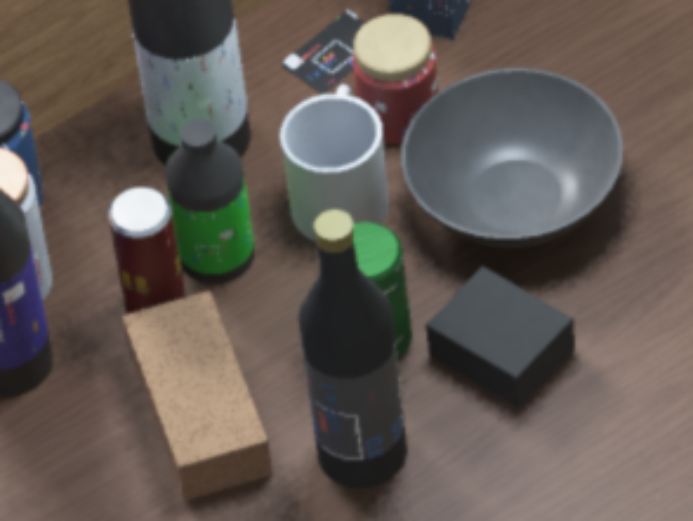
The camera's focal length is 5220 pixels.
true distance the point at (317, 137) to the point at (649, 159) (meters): 0.3
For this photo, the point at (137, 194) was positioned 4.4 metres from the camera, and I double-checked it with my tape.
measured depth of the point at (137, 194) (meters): 4.4
